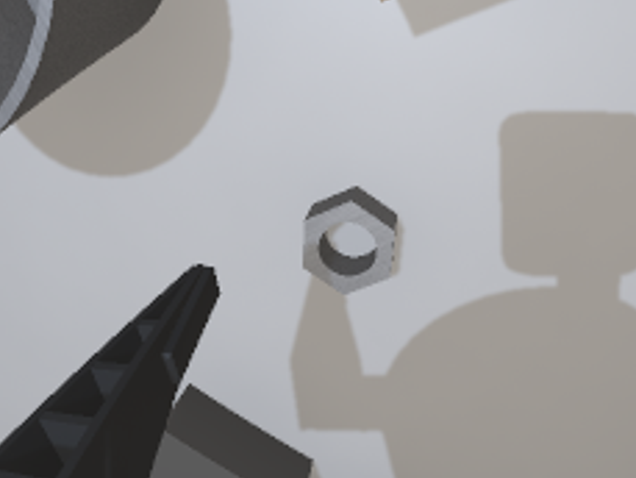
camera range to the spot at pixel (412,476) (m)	0.24
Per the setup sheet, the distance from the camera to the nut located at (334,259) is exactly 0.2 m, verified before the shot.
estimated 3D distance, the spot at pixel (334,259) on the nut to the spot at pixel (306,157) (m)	0.03
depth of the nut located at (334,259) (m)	0.2
